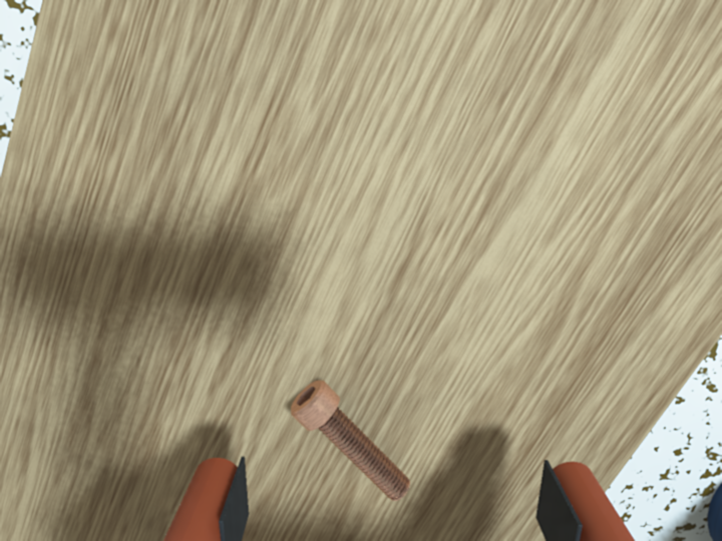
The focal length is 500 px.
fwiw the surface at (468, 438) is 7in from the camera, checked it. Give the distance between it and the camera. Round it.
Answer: 7in.
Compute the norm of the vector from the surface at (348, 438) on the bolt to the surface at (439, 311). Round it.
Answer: 2in.
